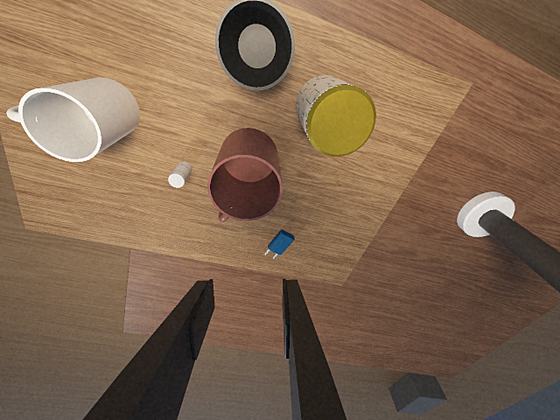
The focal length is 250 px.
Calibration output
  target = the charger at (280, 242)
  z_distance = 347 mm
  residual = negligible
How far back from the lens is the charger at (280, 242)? 347 mm
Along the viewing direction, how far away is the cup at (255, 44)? 230 mm
